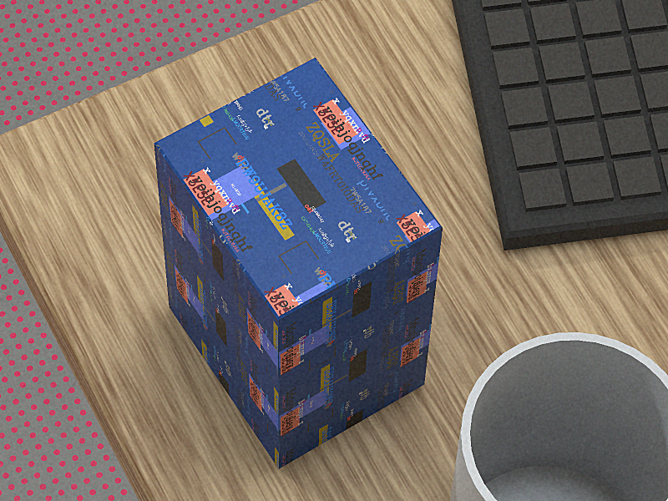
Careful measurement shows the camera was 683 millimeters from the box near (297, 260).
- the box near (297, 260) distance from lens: 683 millimeters
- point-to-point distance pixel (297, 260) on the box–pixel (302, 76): 60 millimeters
